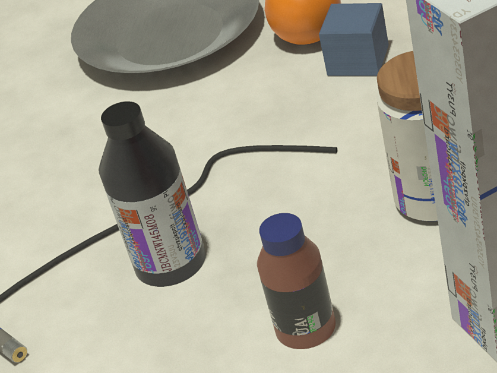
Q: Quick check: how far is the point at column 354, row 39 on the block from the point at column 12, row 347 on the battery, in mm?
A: roughly 414 mm
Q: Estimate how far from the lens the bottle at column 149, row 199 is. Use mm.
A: roughly 914 mm
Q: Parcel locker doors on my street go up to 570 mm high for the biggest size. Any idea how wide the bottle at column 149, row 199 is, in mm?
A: roughly 58 mm
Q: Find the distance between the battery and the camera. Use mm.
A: roughly 927 mm
